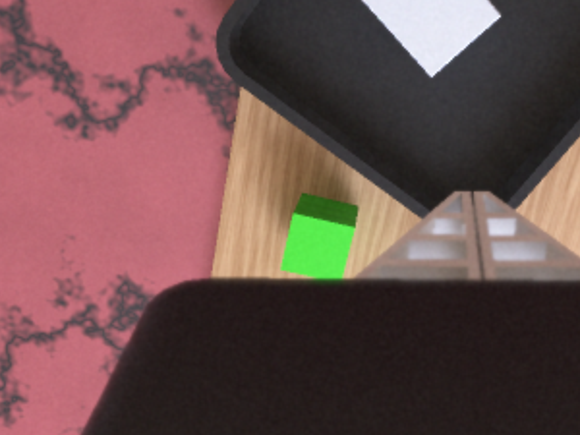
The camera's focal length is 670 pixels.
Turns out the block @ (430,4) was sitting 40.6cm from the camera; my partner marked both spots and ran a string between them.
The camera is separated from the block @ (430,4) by 40.6cm.
